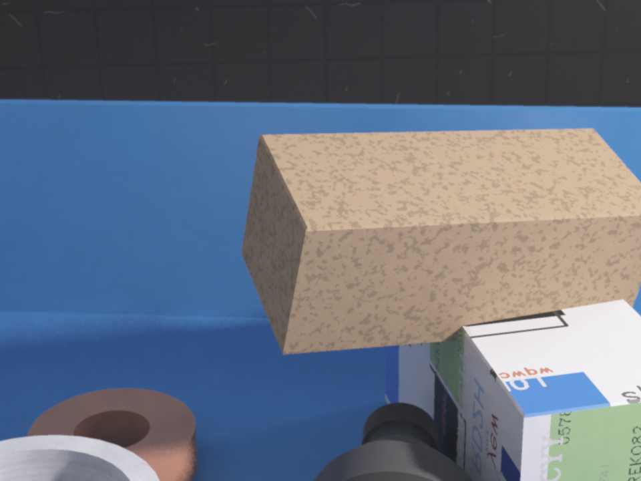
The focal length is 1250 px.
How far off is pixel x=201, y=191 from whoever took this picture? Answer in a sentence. The camera is separated from pixel x=201, y=191 by 639mm.
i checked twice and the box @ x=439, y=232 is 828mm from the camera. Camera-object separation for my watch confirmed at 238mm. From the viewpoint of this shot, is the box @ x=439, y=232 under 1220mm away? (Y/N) Y
